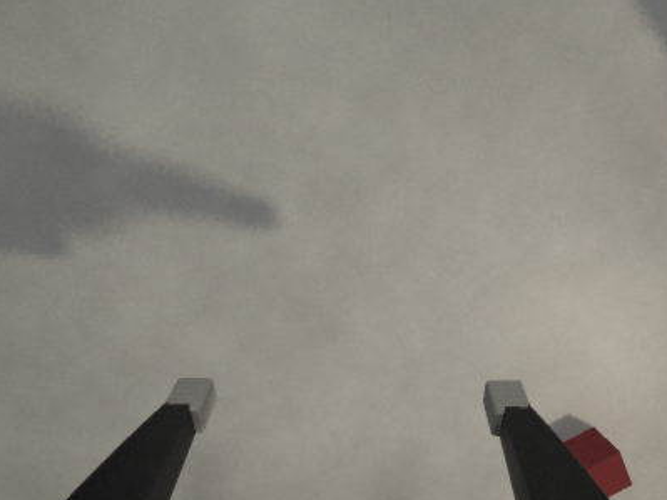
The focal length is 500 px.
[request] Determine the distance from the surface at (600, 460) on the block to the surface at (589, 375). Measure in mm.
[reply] 43 mm.
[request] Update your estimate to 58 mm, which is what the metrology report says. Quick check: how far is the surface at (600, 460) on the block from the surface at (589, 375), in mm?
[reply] 58 mm.
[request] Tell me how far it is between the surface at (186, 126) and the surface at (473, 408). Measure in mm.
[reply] 257 mm.
